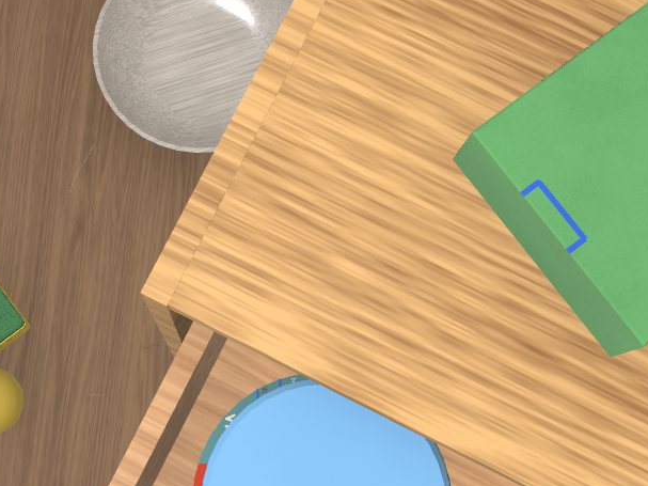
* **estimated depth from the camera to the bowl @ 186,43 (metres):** 0.83
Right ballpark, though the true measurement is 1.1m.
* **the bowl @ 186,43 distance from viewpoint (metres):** 1.1
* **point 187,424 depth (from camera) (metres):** 0.67
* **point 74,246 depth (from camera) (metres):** 1.06
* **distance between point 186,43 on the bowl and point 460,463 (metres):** 0.56
